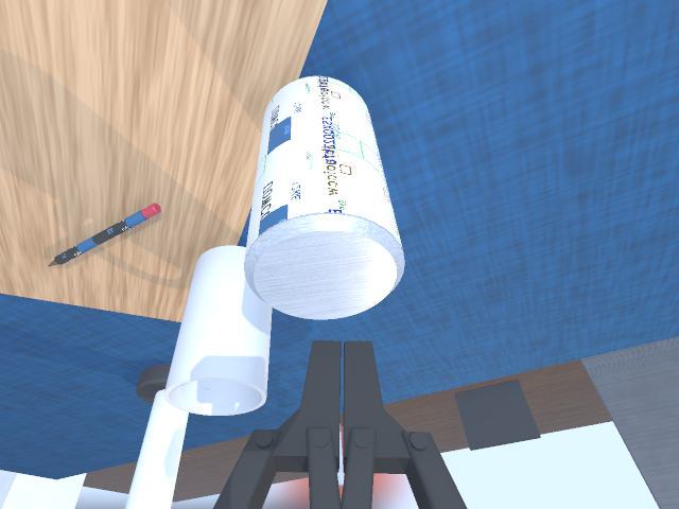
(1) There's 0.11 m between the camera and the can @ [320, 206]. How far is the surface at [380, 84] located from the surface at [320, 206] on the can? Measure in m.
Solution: approximately 0.1 m
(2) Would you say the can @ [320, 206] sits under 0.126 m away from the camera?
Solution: yes
